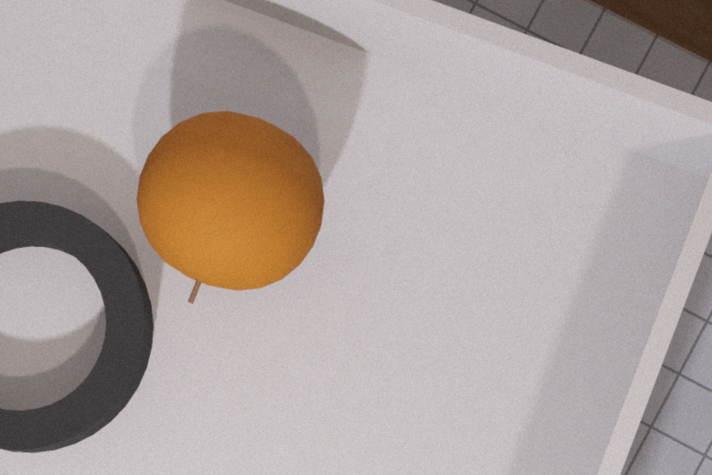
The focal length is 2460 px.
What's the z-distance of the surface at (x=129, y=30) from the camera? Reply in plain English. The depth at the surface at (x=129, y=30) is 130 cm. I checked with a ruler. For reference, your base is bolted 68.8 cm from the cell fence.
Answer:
The camera is separated from the surface at (x=129, y=30) by 130 cm.
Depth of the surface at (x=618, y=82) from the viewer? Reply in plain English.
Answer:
In camera coordinates, the surface at (x=618, y=82) has a depth of 113.8 cm.
